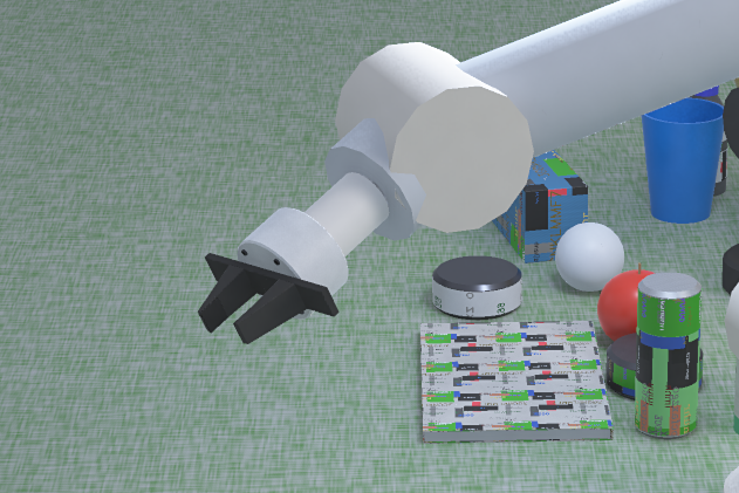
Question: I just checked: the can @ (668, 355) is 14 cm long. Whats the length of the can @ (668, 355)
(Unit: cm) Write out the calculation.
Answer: Real size = 14.0 cm (from the question)
Answer: 14.0 cm
